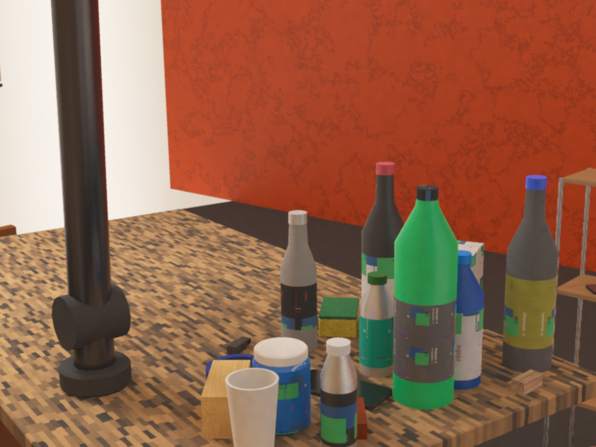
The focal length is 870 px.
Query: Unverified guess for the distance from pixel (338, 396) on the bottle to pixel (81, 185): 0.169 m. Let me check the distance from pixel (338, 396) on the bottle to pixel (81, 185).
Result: 0.463 m
